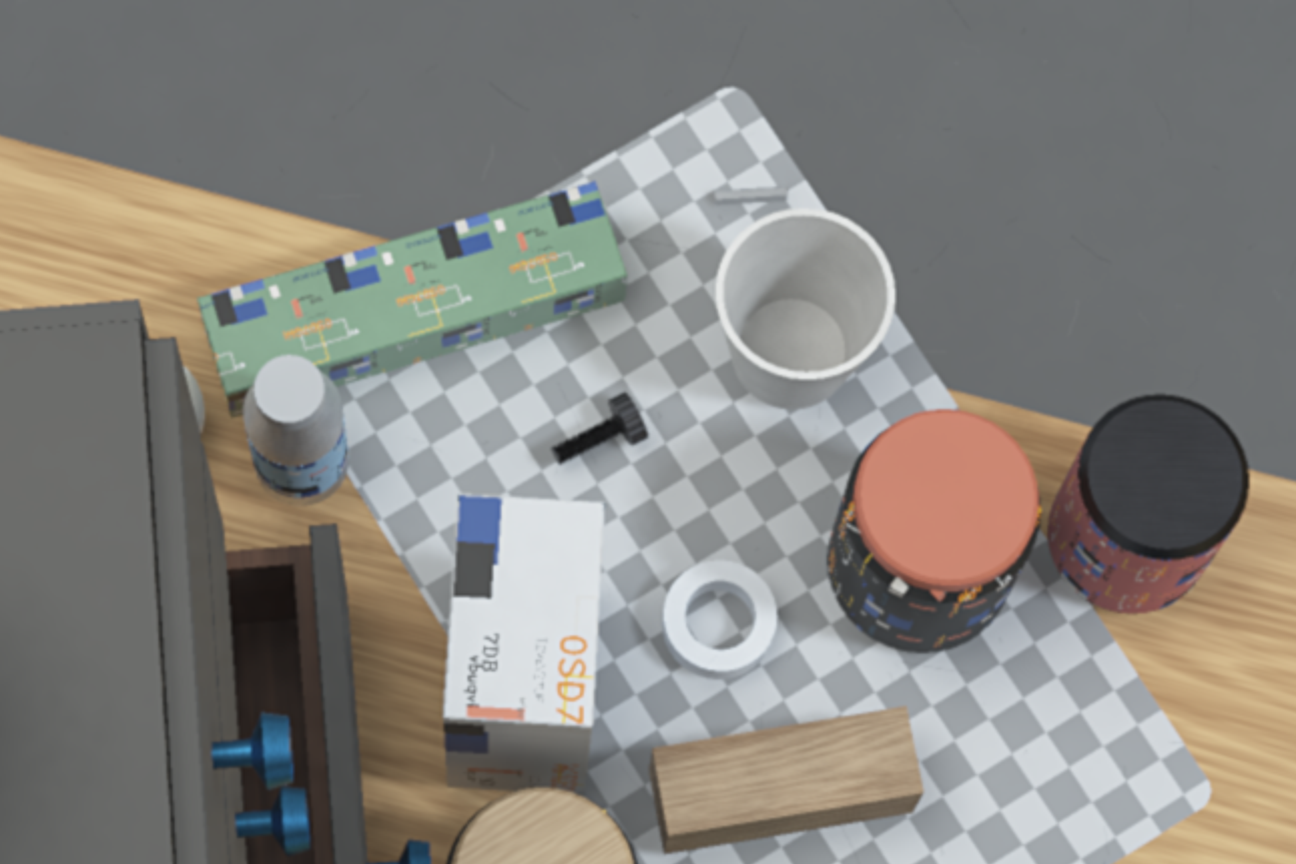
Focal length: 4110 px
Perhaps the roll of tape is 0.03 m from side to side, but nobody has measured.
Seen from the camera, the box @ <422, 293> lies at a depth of 1.86 m.
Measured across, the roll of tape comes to 0.05 m.
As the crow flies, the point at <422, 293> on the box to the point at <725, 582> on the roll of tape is 0.19 m.
